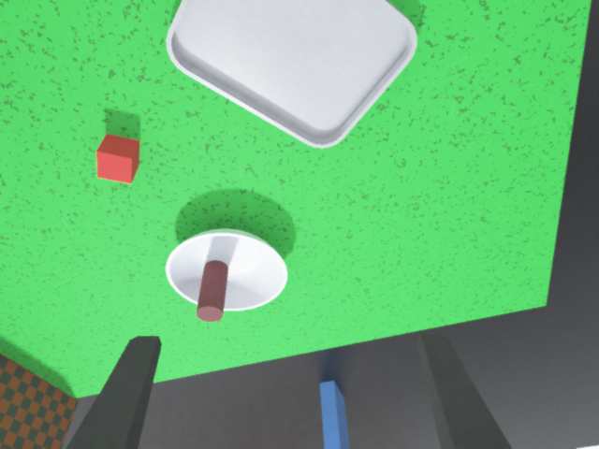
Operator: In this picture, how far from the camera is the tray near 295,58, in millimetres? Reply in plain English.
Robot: The distance between the lens and the tray near 295,58 is 301 mm.
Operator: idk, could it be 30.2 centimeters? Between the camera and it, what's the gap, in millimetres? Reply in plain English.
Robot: Relative to the camera, the tray near 295,58 sits at a depth of 301 mm.
